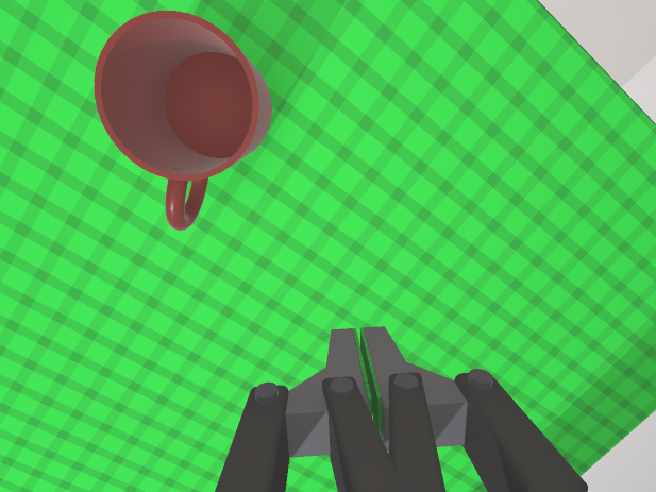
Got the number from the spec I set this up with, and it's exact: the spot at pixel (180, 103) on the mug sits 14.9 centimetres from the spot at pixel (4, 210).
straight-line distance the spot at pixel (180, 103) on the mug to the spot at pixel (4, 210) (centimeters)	14.9
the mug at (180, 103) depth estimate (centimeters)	24.1
